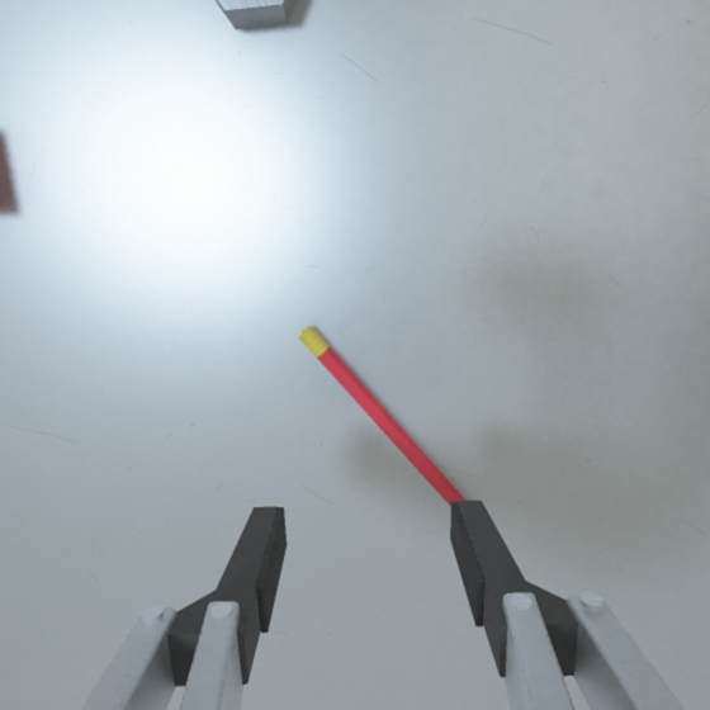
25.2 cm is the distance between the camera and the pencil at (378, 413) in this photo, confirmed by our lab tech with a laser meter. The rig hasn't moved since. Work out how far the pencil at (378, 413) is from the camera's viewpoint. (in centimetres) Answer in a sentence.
Relative to the camera, the pencil at (378, 413) sits at a depth of 25.2 cm.
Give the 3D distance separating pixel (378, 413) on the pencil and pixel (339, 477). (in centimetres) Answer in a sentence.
The Euclidean distance from pixel (378, 413) on the pencil to pixel (339, 477) measures 4.3 cm.
